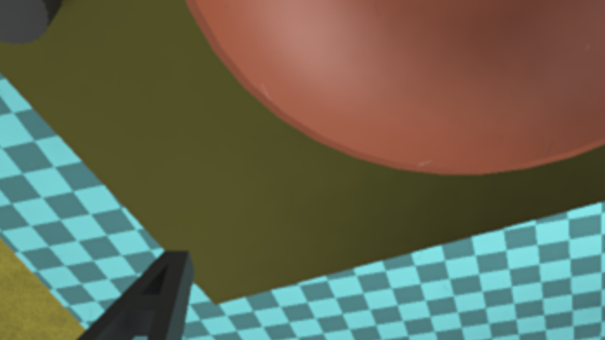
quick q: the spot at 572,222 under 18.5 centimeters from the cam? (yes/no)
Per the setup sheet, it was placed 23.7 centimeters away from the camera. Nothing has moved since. no
